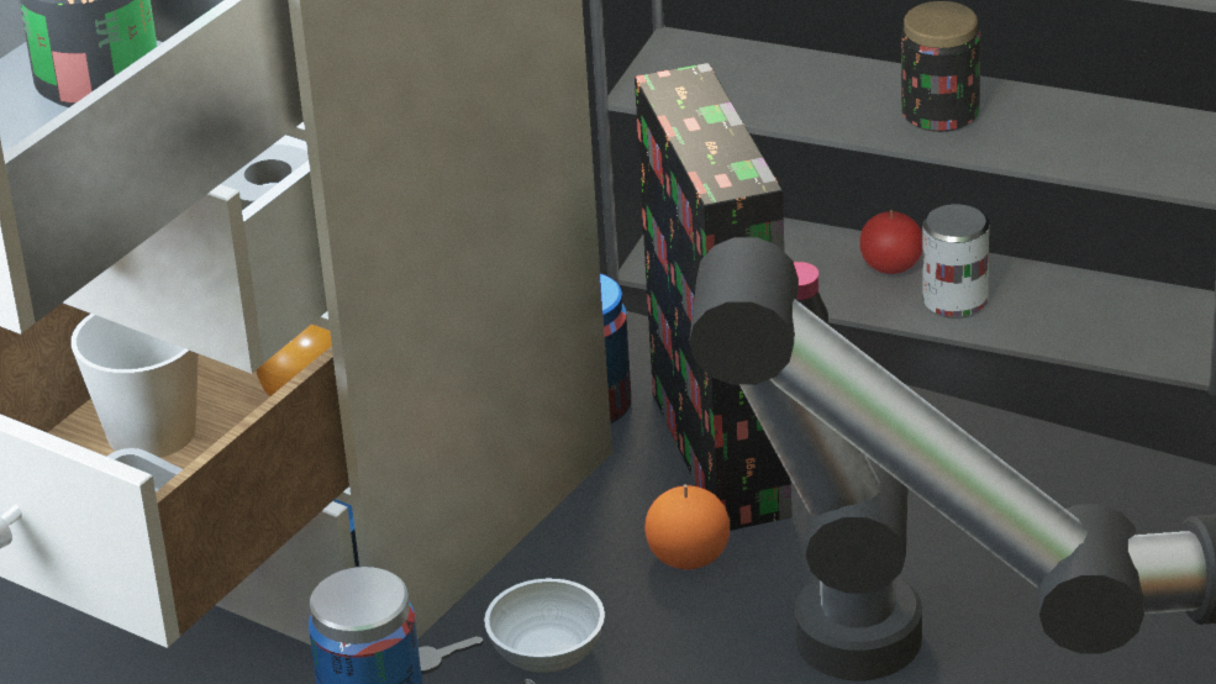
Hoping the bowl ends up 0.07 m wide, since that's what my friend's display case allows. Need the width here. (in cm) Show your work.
Depth ≈ 228.7 cm
Edges: (485, 625), (601, 625)
Apparent size = 601 - 485 = 116 px
Focal length ≈ 3340 px
Actual size = depth × apparent size / focal length = 228.7 × 116 / 3340 = 7.9 cm
